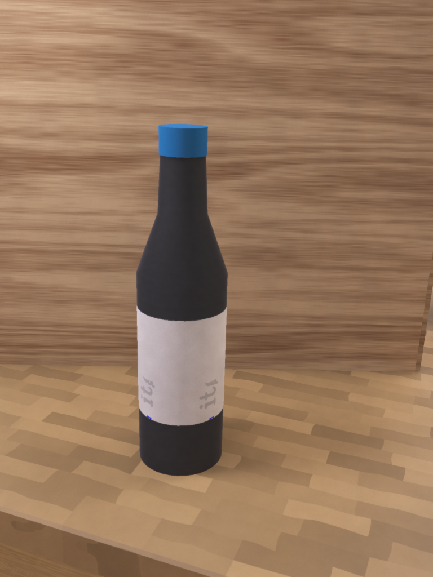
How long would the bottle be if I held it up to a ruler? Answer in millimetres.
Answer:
Probably 233 mm.
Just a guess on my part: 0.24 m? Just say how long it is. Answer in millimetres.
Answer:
Somewhere around 233 mm.
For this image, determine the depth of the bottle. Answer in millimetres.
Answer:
The camera is 382 mm from the bottle.
